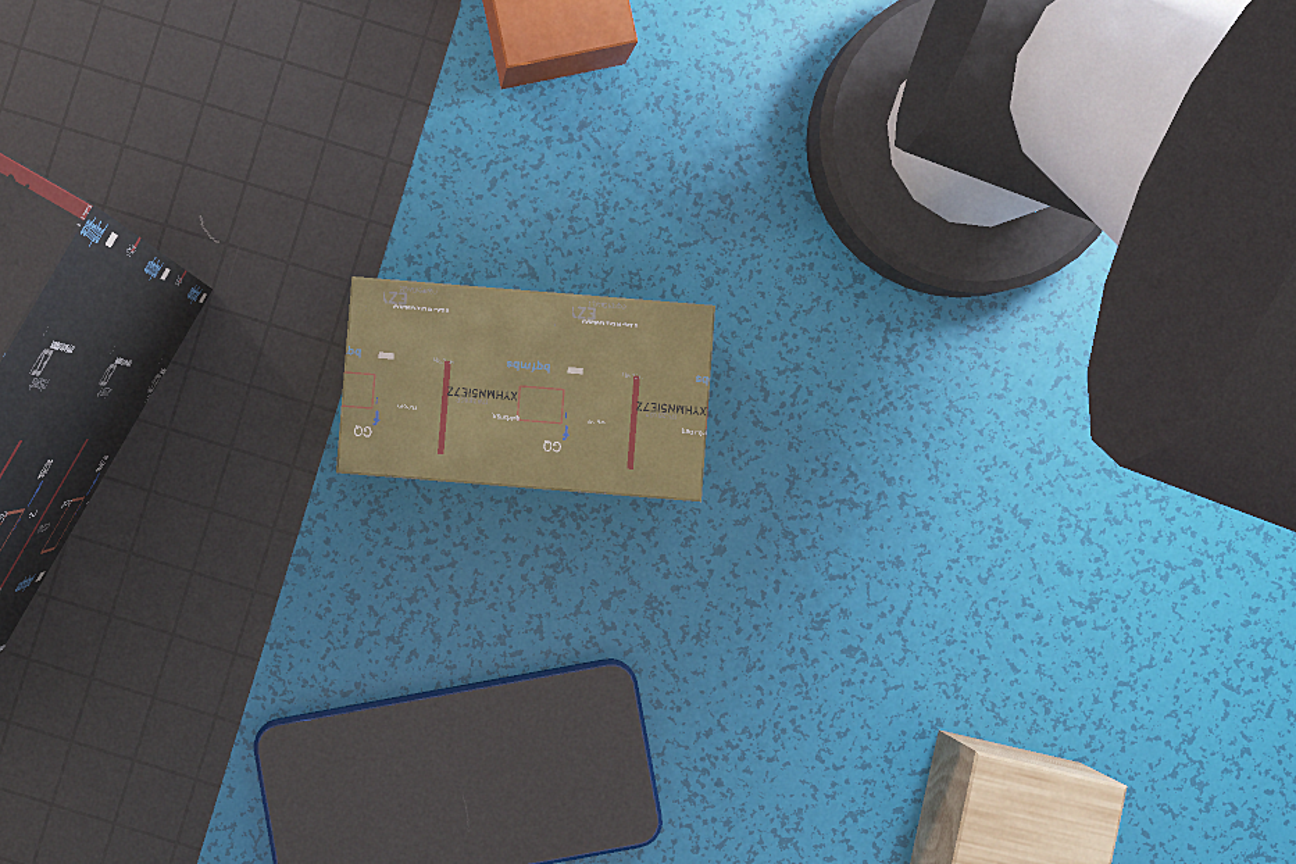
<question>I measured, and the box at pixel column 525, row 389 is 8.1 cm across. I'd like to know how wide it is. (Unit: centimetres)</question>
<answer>8.1 cm</answer>
